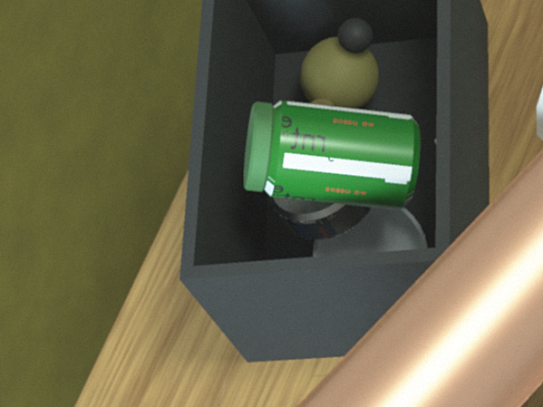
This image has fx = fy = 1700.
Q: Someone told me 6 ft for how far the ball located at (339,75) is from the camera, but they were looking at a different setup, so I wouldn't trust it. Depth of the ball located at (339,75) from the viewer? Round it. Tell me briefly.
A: The z-distance from the camera to the ball located at (339,75) is 5 ft.
